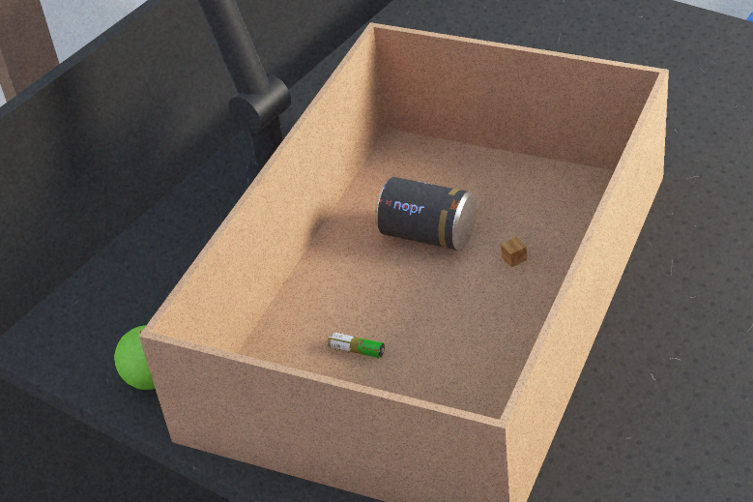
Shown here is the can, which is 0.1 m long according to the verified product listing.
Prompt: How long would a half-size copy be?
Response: It works out to 0.05 m.

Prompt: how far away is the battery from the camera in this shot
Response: That's 1.3 m.

